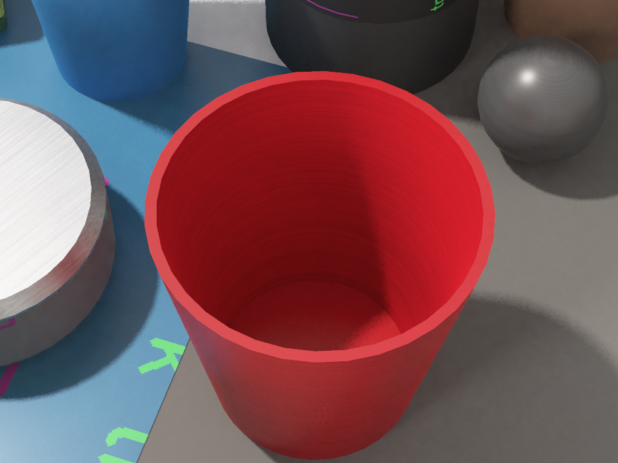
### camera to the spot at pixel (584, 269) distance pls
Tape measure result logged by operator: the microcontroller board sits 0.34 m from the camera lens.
The range from the camera to the spot at pixel (584, 269) is 0.45 m.

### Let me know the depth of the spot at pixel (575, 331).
The camera sees the spot at pixel (575, 331) at a depth of 0.437 m.

